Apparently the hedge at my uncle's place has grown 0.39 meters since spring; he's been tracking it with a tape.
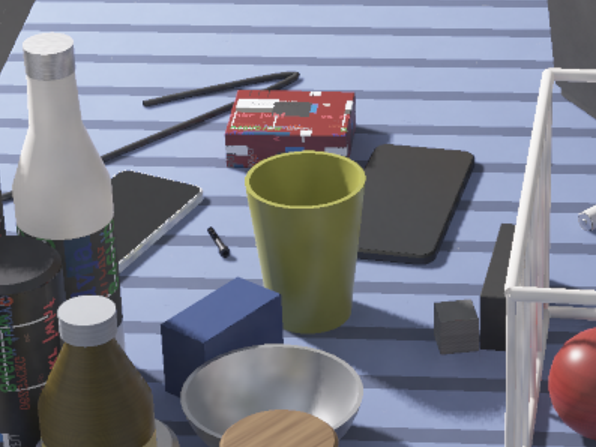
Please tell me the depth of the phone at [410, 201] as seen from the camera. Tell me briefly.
The z-distance from the camera to the phone at [410, 201] is 1.71 meters.

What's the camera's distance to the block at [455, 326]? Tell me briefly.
The camera sees the block at [455, 326] at a depth of 1.54 meters.

